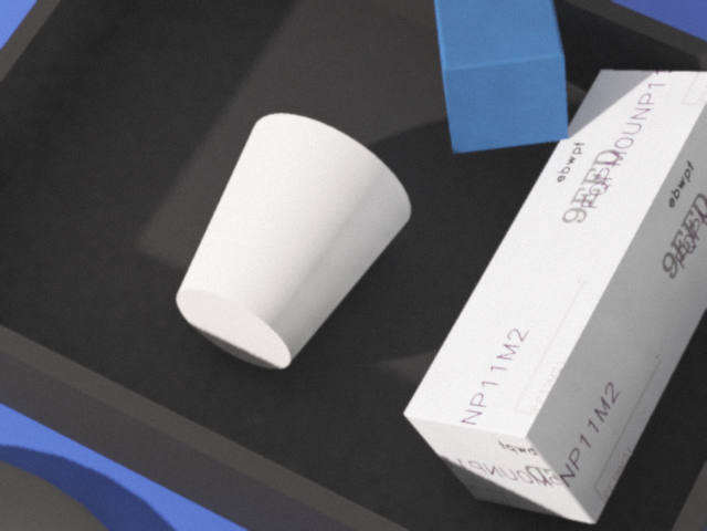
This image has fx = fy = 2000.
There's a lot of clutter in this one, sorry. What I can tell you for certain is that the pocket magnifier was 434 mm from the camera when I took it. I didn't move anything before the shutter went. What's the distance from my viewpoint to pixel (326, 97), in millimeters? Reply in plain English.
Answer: It's roughly 1044 mm from the lens.
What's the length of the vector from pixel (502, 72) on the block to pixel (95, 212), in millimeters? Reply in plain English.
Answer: ~227 mm
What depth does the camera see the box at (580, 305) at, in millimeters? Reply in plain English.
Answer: Around 882 mm.
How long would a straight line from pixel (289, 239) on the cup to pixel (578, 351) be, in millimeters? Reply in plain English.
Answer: Somewhere around 143 mm.
